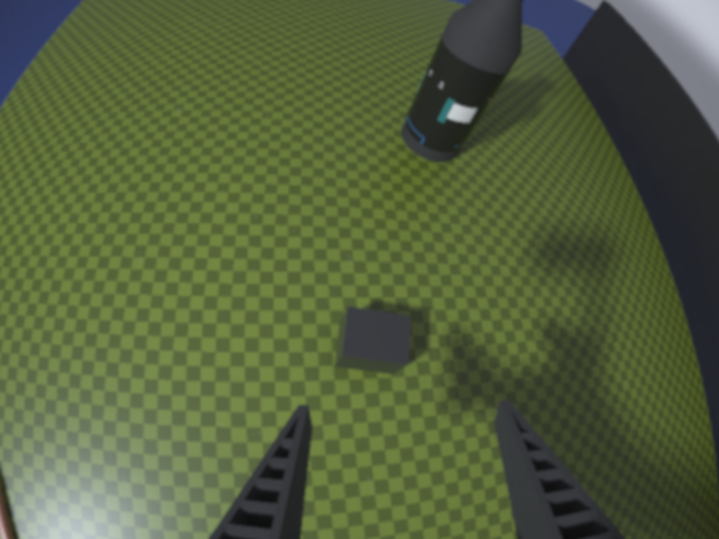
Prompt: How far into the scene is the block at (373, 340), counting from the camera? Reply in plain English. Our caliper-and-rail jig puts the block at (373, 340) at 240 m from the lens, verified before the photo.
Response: That 240 m doesn't fit this picture. I'd estimate 241 mm.

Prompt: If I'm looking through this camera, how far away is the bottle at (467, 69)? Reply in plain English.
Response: Looks like 271 mm.

